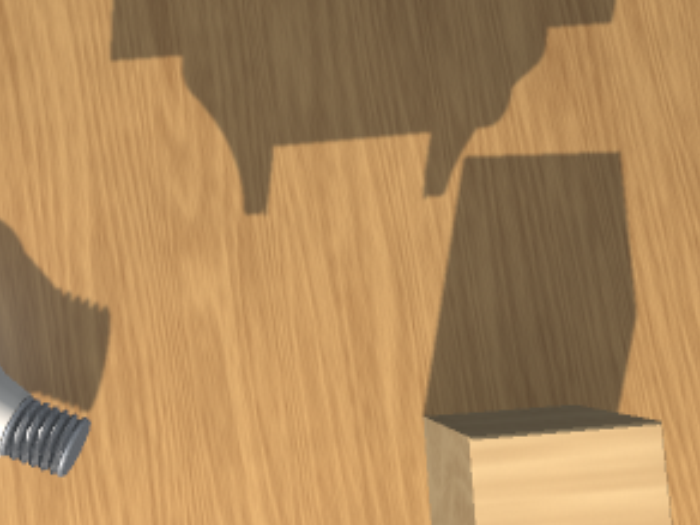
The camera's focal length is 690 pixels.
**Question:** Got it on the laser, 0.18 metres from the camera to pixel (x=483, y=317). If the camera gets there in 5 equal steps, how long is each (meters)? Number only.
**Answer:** 0.036

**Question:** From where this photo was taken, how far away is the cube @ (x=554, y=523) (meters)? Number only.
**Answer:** 0.135

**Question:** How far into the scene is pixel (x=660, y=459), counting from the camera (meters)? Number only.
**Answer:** 0.139

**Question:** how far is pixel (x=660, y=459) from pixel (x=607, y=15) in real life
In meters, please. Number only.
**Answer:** 0.123

